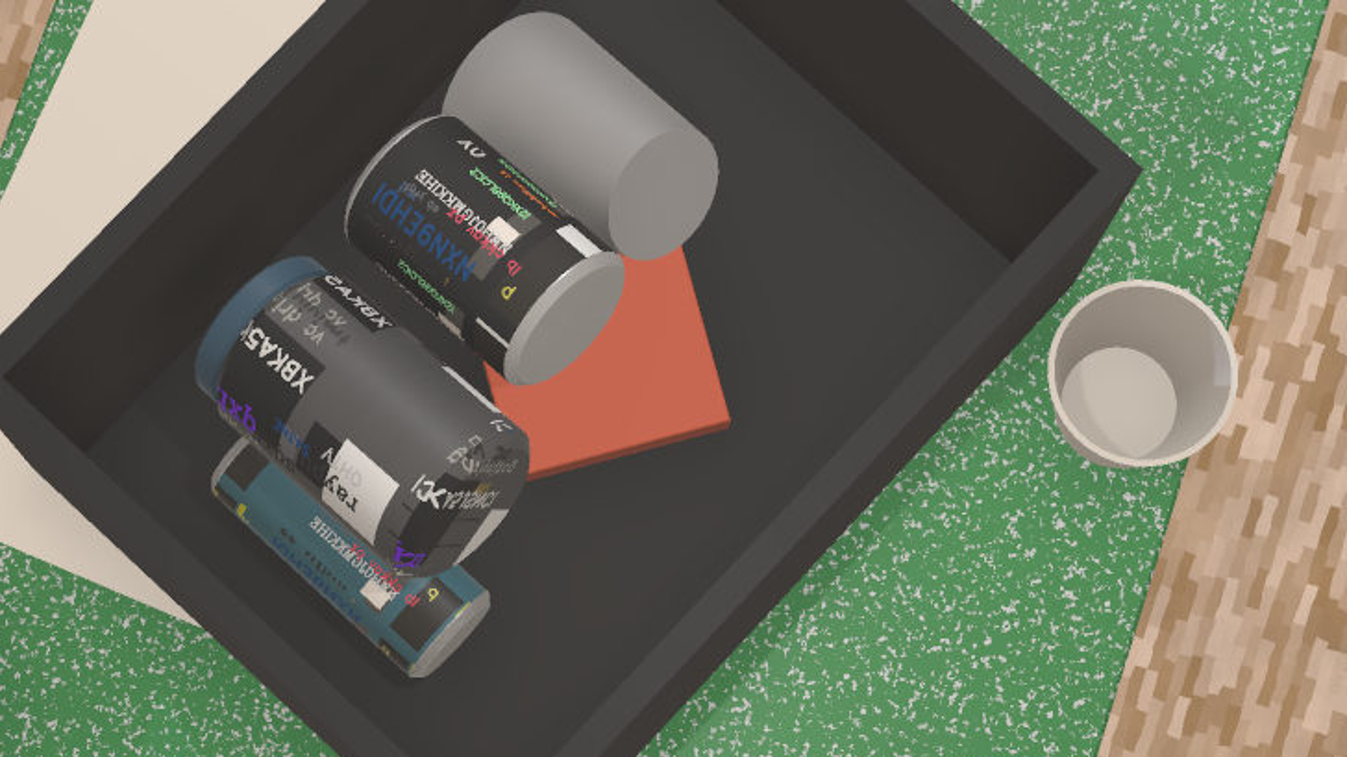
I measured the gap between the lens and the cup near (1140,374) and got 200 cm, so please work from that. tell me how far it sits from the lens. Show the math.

Depth = 200.0 cm (your figure)
So the depth is 200.0 cm.
